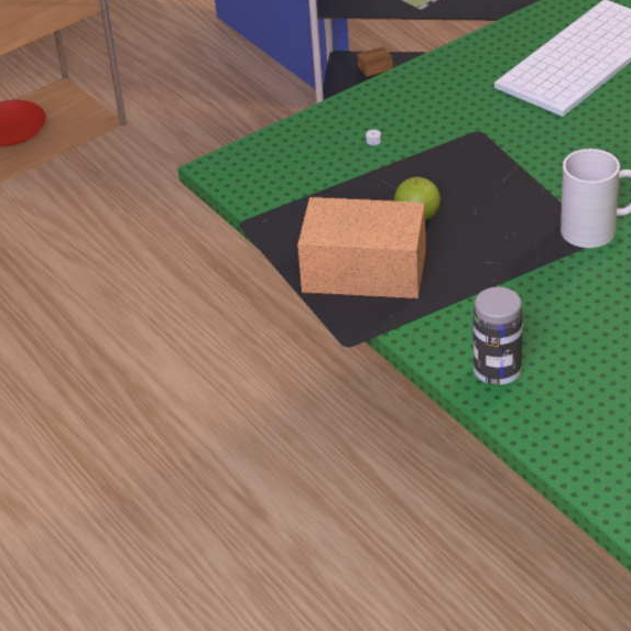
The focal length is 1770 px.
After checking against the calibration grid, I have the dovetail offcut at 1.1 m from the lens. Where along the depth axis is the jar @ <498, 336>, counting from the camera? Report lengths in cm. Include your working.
True size ≈ 12.6 cm
Edge pixels: (498, 287), (498, 383)
Size in the image = 383 - 287 = 96 px
Depth = focal length · true size / size in the image = 1770 · 12.6 / 96 = 232.3 cm
